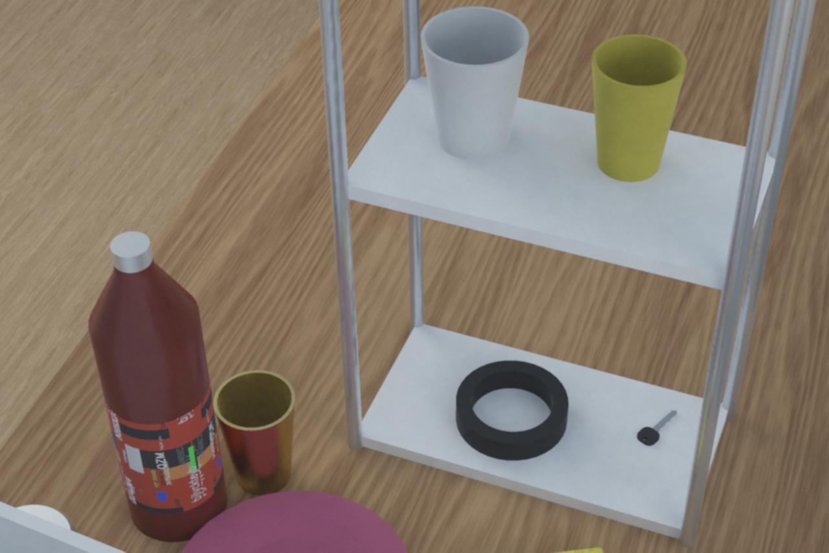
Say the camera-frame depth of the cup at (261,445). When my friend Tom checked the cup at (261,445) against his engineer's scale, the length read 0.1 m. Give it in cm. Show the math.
True span ≈ 10.0 cm (as stated)
Edge pixels: (254, 370), (254, 495)
Span in pixels = 495 - 370 = 125 px
Focal length ≈ 1510 px
Depth = focal length · true span / span in pixels = 1510 · 10.0 / 125 = 120.8 cm
